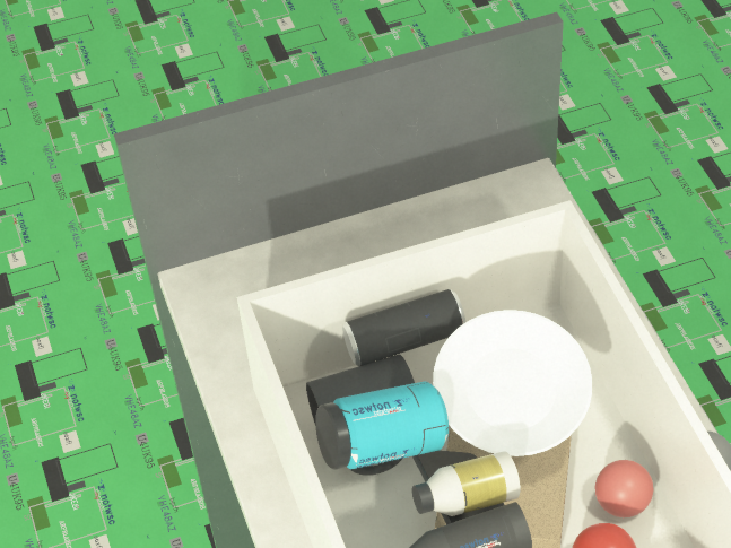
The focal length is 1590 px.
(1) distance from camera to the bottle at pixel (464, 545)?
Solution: approx. 5 feet
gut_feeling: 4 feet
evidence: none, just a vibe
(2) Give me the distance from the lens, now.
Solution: approx. 5 feet
